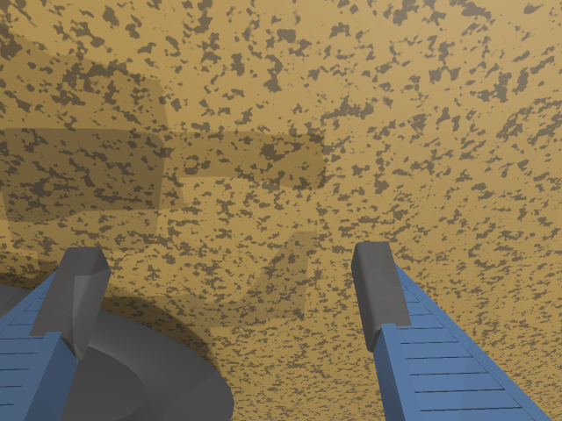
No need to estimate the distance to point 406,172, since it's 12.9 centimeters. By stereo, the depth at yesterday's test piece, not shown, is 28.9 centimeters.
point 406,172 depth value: 12.9 centimeters
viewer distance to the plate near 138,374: 21.1 centimeters
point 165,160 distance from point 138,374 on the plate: 13.9 centimeters
